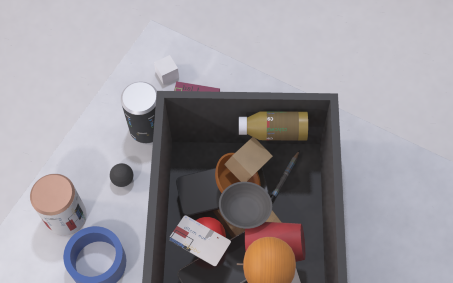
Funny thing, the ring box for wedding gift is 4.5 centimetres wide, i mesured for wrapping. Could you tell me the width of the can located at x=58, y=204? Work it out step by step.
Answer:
Depth ≈ 118.6 cm
Edge pixels: (40, 217), (76, 191)
Apparent size = √((76 − 40)² + (217 − 191)²) = 44 px
Focal length ≈ 720 px
Actual size = depth × apparent size ÷ focal length = 118.6 × 44 ÷ 720 = 7.2 cm
